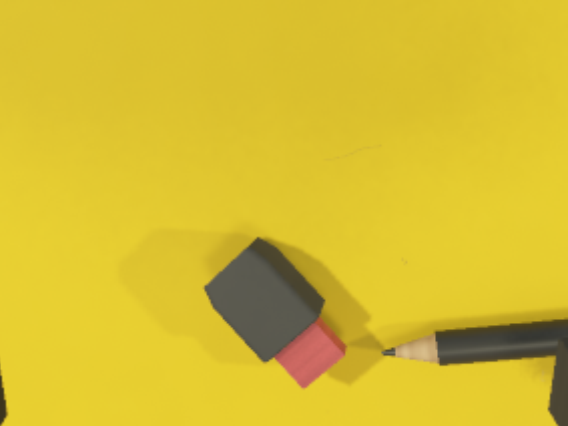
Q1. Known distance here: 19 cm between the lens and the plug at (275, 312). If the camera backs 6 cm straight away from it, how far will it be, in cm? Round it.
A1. 25 cm

